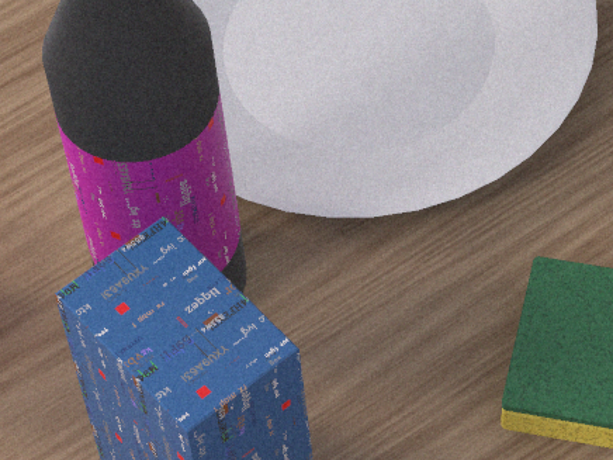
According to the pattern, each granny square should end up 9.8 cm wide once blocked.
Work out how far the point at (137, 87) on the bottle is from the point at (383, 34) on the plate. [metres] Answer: Estimated: 0.285 metres.
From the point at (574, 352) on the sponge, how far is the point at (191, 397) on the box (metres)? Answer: They're about 0.236 metres apart.
